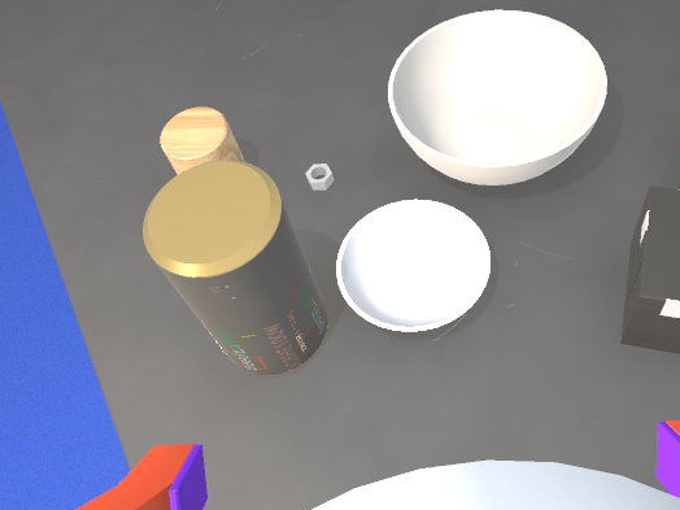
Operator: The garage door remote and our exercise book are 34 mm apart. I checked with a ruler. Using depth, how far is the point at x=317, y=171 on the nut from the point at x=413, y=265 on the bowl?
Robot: 102 mm
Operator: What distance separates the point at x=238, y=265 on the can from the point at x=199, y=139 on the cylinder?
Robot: 152 mm
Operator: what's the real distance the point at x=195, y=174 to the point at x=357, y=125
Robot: 192 mm
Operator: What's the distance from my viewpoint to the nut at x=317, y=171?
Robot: 478 mm
